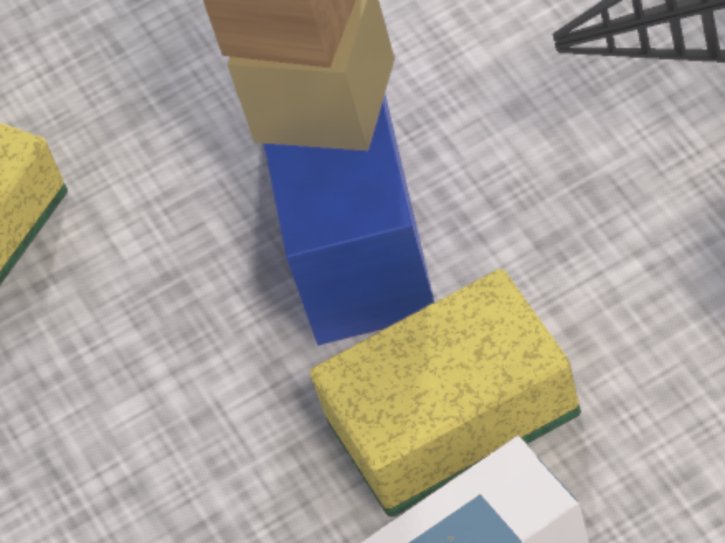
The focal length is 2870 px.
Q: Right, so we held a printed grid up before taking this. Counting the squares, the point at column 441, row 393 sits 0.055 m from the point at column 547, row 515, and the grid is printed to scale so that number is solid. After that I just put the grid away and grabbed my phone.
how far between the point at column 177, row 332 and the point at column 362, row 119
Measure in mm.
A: Measured in 3D, the distance from the point at column 177, row 332 to the point at column 362, row 119 is 100 mm.
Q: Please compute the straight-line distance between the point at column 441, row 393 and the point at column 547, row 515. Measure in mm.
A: Measured in 3D, the distance from the point at column 441, row 393 to the point at column 547, row 515 is 55 mm.
